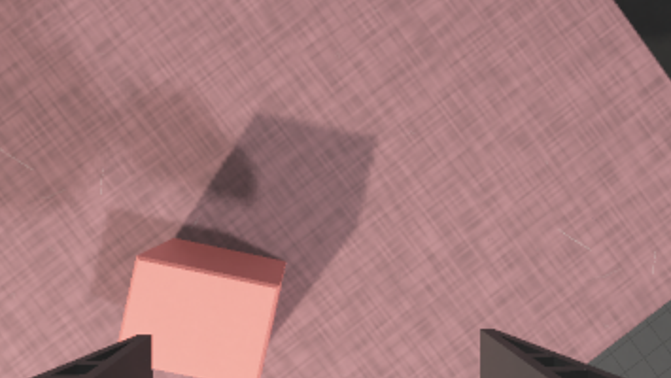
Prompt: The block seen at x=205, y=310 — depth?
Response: The camera is 249 mm from the block seen at x=205, y=310.

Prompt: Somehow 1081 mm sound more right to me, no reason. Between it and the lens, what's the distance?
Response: The block seen at x=205, y=310 sits about 249 mm away.

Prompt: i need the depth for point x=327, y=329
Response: It's about 321 mm away.

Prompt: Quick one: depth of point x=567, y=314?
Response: It's roughly 327 mm from the lens.

